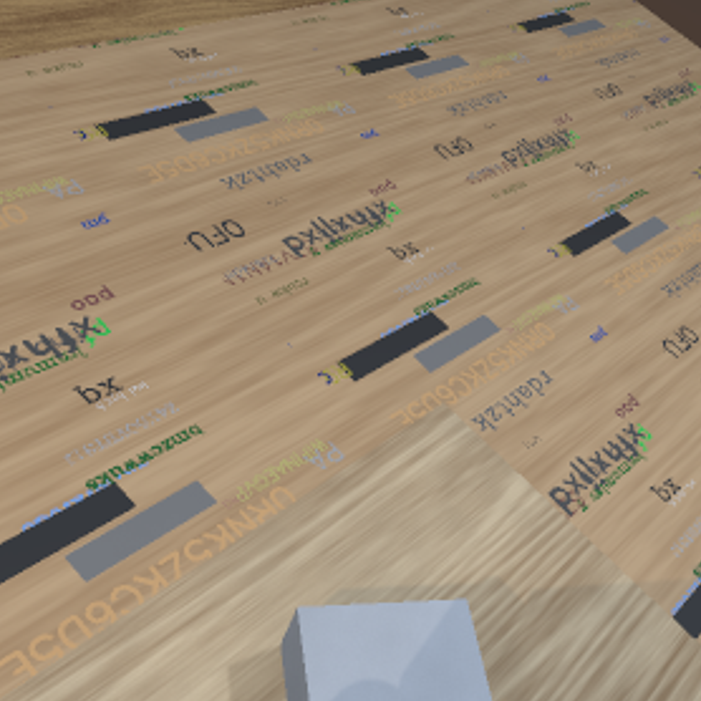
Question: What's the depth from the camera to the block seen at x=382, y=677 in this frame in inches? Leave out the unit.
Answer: 11.8

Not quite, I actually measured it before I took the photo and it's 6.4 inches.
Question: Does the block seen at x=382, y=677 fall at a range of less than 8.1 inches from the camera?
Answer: yes

